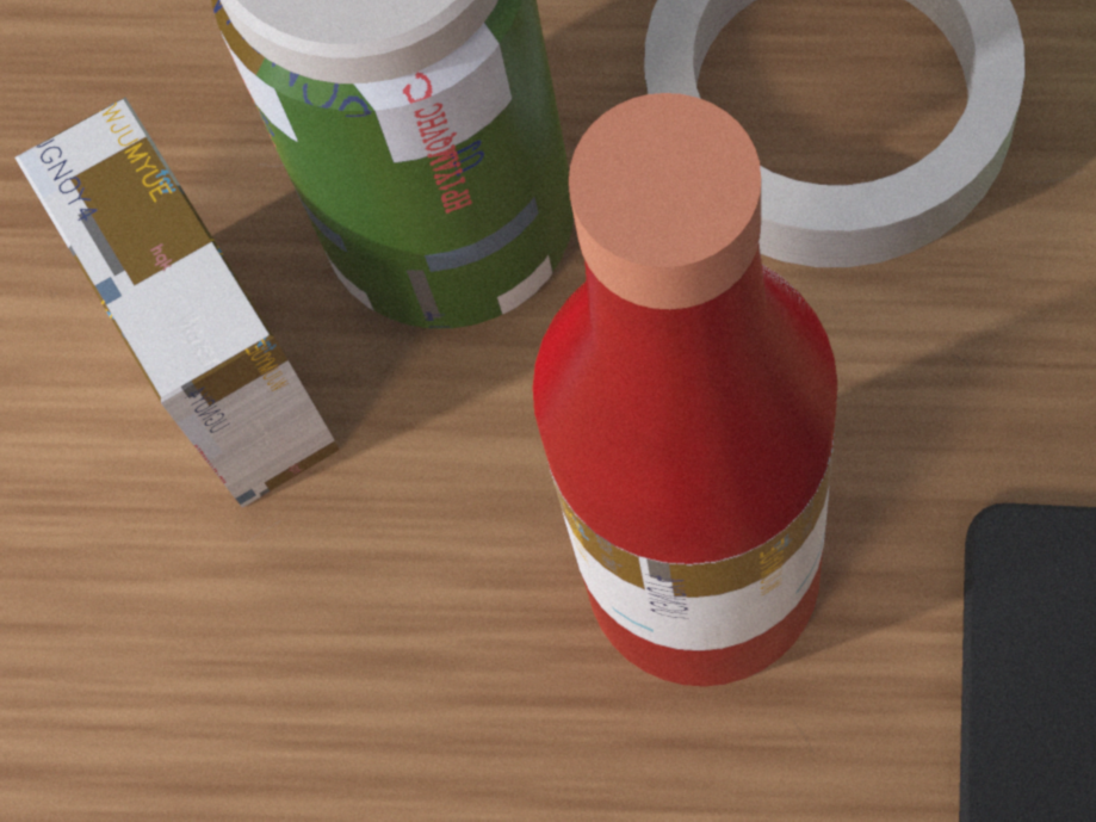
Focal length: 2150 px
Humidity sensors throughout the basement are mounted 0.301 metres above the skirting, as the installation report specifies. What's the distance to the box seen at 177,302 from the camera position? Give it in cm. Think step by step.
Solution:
Real size ≈ 2.8 cm
Edges: (122, 336), (232, 271)
Size in pixels = √((232 − 122)² + (336 − 271)²) = 128 px
Distance from the camera = focal length × real size / size in pixels = 2150 × 2.8 / 128 = 47.0 cm
